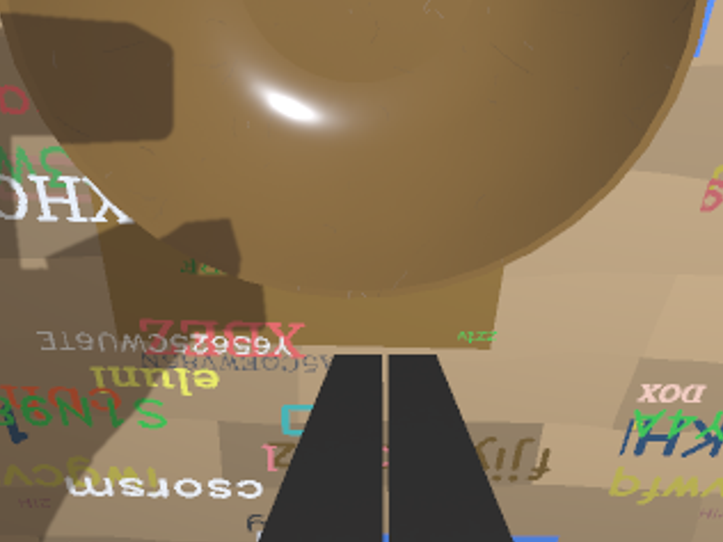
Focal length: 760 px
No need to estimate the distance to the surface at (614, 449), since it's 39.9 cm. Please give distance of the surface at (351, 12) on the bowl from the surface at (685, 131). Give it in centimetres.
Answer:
Approx. 13.6 cm.
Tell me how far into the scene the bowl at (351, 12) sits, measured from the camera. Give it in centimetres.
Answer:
Approx. 25.7 cm.
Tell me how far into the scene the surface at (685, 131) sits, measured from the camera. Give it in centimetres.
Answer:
Approx. 28.8 cm.
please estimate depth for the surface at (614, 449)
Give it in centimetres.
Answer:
39.9 cm.
